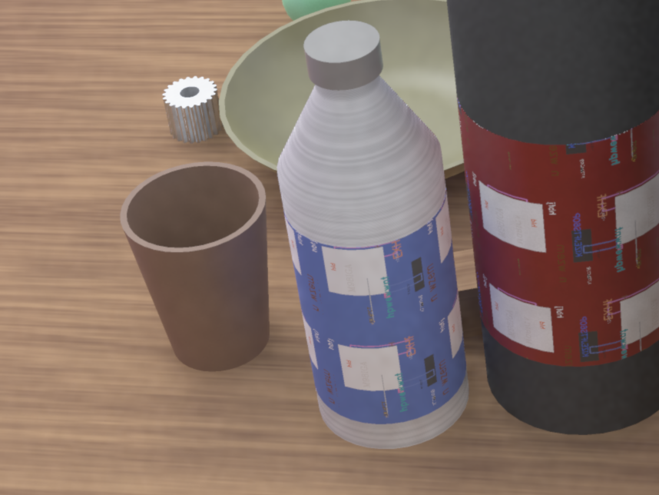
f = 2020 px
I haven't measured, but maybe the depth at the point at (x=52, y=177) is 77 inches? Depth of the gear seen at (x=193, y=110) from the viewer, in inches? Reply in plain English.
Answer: Relative to the camera, the gear seen at (x=193, y=110) sits at a depth of 42.1 inches.
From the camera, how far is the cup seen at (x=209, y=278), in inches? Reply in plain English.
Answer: Along the camera's viewing axis, the cup seen at (x=209, y=278) is 35.2 inches out.
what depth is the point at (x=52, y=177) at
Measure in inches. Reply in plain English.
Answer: The z-distance from the camera to the point at (x=52, y=177) is 42.3 inches.
